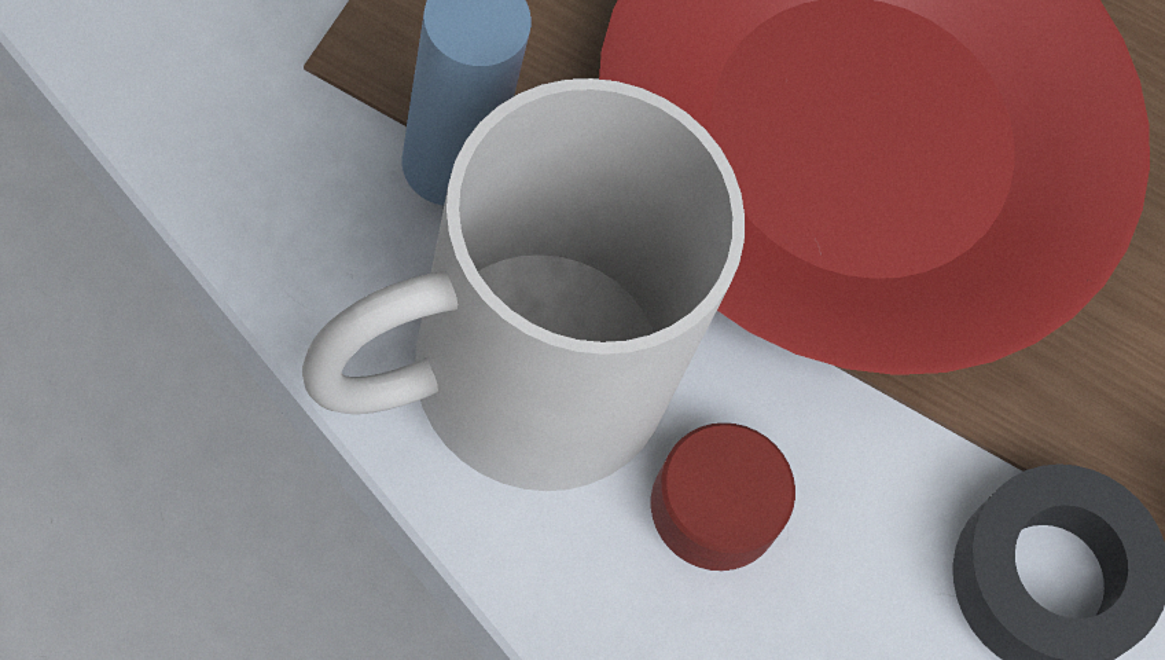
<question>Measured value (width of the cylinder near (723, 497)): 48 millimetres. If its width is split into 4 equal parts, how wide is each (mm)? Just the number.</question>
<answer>12</answer>
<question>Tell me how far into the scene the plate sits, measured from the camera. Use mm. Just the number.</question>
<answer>906</answer>
